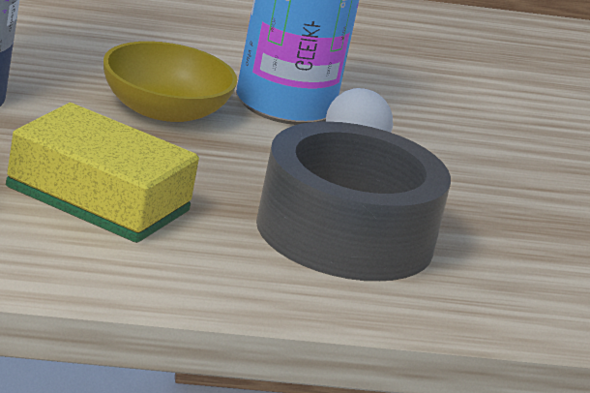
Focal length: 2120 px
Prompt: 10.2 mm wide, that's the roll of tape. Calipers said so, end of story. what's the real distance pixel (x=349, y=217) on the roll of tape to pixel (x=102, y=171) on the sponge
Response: around 13.9 centimeters

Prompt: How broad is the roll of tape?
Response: About 10.2 centimeters, going by the photo. Is 10.2 mm a typo?

